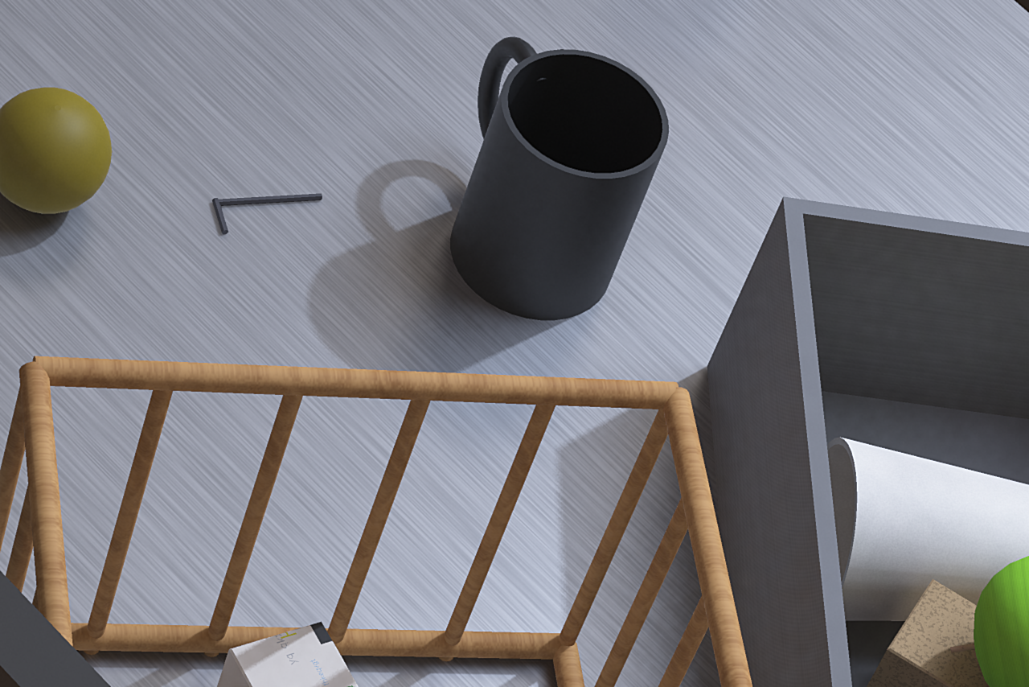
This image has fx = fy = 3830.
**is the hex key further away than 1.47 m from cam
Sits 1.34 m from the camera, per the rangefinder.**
no

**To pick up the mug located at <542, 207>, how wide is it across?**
0.06 m

